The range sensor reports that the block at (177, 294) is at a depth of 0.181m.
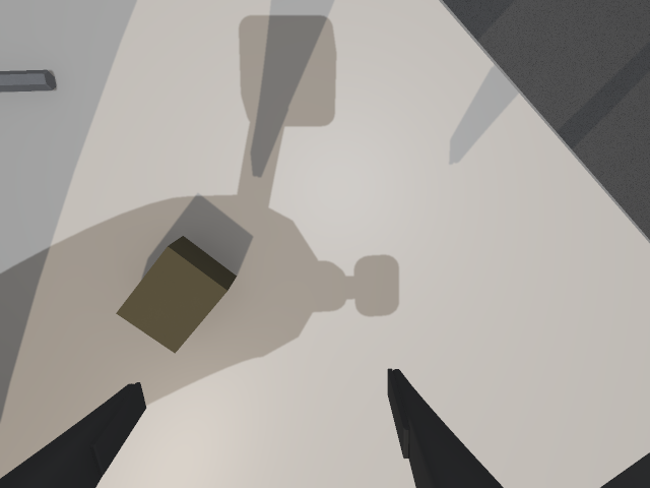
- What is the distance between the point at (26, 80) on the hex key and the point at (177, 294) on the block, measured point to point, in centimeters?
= 11.9
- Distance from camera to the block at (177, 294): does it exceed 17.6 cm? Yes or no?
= yes
